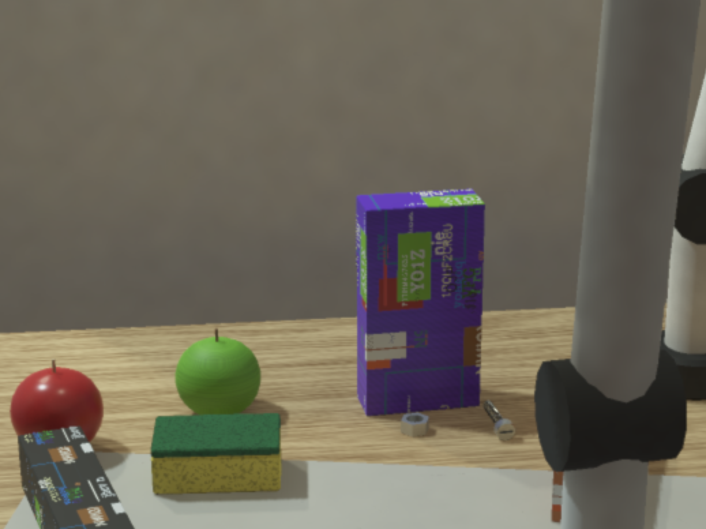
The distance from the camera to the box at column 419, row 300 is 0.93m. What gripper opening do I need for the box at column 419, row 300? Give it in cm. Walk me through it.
Distance from the camera = 93.0 cm (from the question)
Endpoints: (357, 302), (481, 302)
Size in pixels = 481 - 357 = 124 px
Focal length: about 1710 px
Physical size = distance from the camera * size in pixels / focal length = 93.0 * 124 / 1710 = 6.7 cm
